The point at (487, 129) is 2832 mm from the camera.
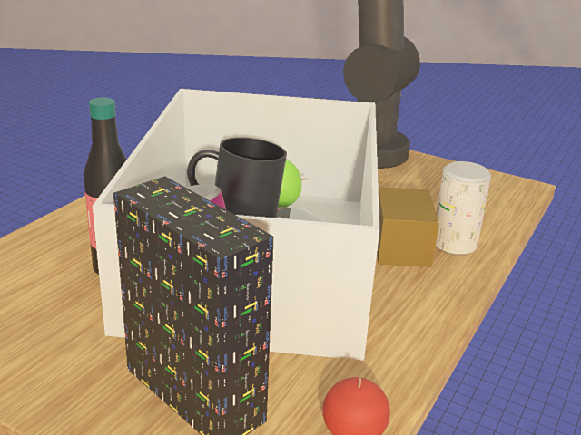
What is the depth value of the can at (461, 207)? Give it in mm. About 807 mm.
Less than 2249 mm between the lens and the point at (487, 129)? No.
